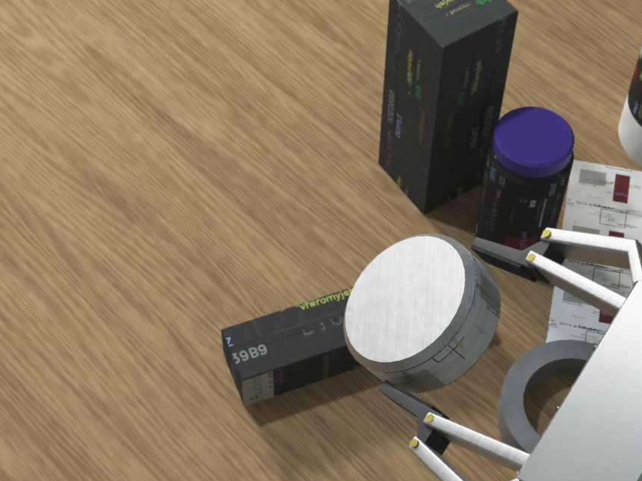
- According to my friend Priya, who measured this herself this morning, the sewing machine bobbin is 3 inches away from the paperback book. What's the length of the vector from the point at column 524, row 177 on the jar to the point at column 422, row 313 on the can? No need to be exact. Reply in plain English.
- Roughly 11 inches.
